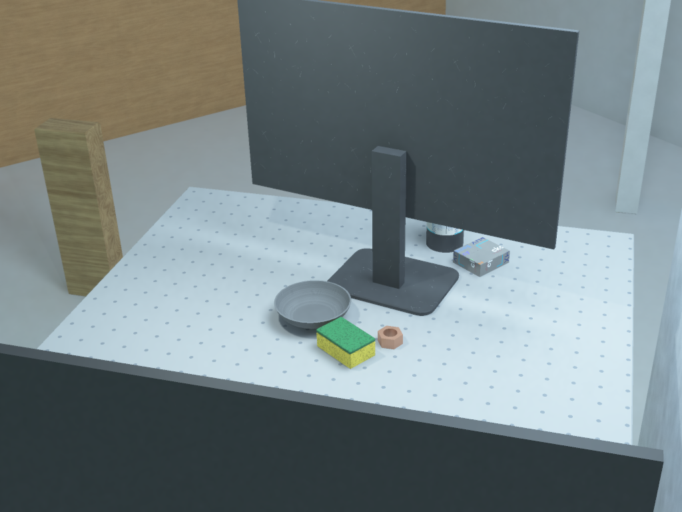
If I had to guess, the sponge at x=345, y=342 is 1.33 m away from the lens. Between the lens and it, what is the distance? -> 1.52 m
